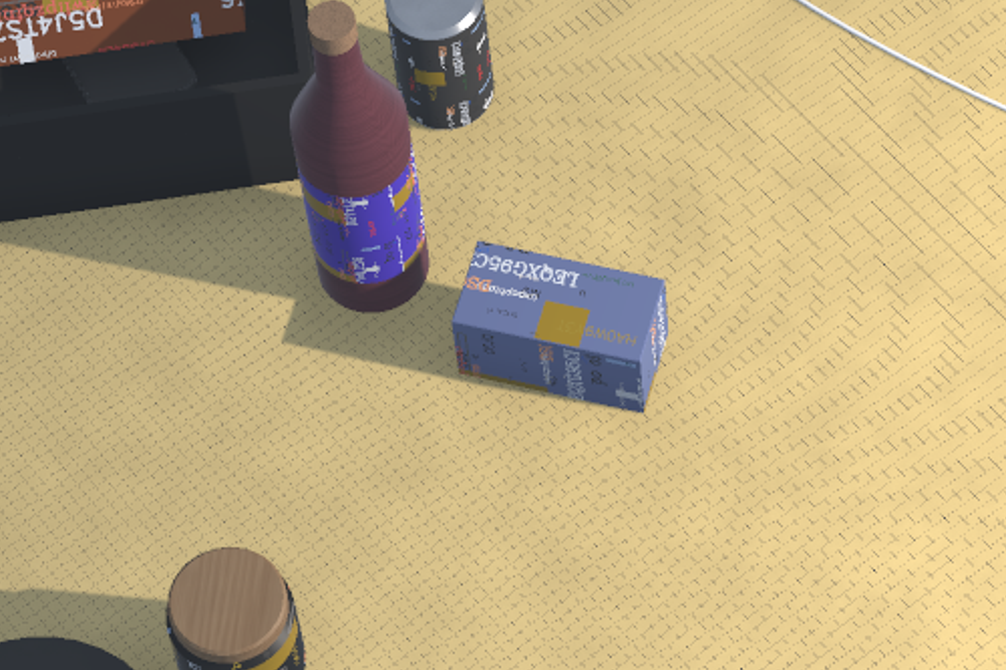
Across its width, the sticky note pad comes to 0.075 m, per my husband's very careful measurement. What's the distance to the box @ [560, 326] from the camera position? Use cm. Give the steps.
True size ~ 9.0 cm
Edge pixels: (545, 392), (573, 262)
Size in the image = sqrt((573 - 545)**2 + (392 - 262)**2) = 133 px
Focal length ~ 4670 px
Distance from the camera = focal length * true size / size in the image = 4670 * 9.0 / 133 = 316.0 cm
